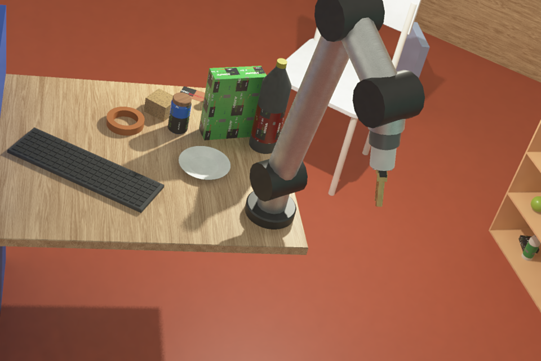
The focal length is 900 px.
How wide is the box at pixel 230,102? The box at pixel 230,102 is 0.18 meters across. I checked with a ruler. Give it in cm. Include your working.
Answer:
Physical size = 18.0 cm (as stated)
There's nothing to calculate: the width is 18.0 cm.
